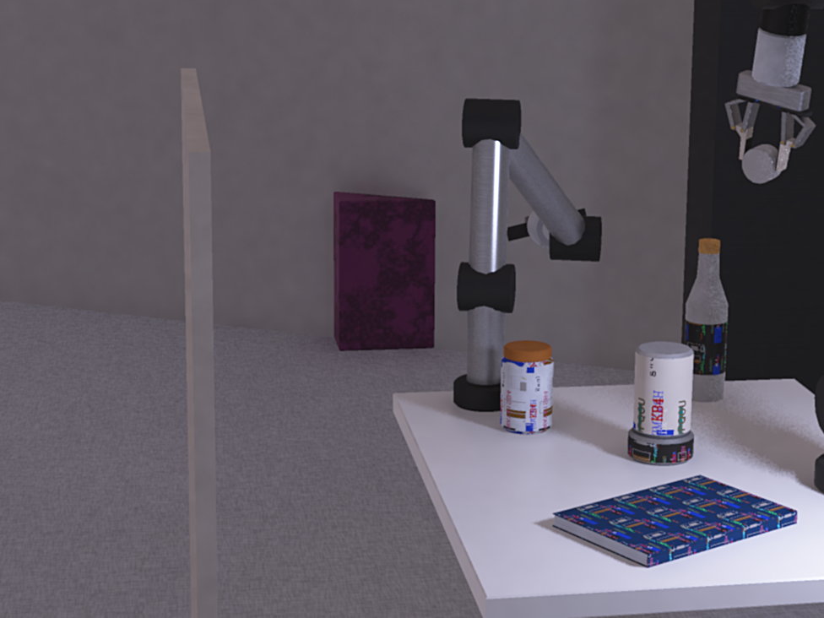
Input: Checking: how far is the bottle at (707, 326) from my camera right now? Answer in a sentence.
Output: It's 255 centimeters away.
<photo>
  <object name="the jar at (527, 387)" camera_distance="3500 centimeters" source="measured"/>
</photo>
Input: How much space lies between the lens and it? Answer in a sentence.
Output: 3500 centimeters can't be right. It looks like about 239 centimeters.
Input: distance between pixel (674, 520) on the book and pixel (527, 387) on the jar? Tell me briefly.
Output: Estimated: 40 centimeters.
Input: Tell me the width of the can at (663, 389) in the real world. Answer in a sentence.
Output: It's about 7 centimeters across.
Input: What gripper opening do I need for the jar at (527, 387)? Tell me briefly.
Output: Around 7 centimeters, I'd say.
